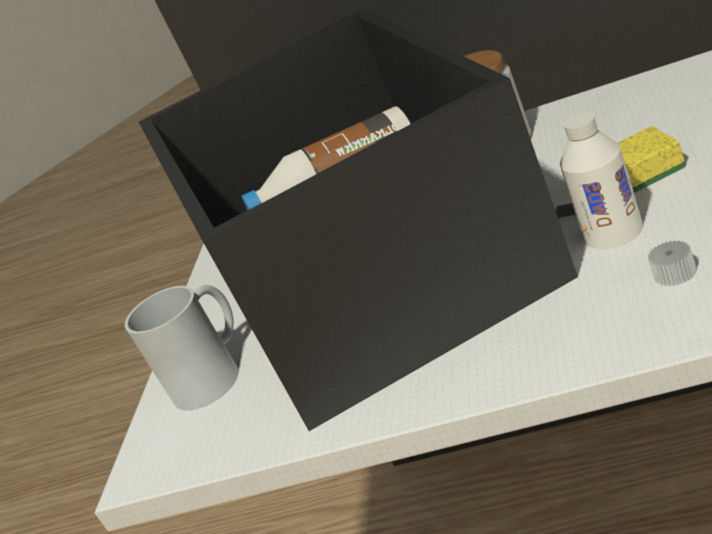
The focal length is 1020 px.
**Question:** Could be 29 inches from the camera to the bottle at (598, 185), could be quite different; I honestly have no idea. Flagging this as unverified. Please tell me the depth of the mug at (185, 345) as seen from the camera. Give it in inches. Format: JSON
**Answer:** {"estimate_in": 40.4}

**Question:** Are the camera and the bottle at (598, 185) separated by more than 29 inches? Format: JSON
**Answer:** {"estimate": true}

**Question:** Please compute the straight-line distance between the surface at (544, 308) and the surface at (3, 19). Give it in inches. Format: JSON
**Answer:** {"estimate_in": 147.6}

